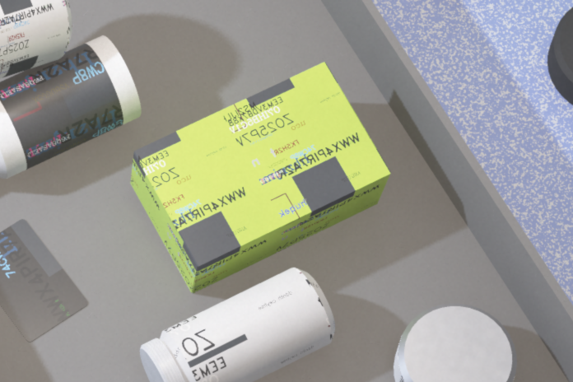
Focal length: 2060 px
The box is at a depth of 1.48m.
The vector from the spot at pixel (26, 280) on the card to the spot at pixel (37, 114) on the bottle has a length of 0.12m.
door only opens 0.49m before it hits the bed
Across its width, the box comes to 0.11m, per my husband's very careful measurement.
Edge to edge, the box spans 0.11m.
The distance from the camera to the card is 1.5m.
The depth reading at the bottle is 1.48m.
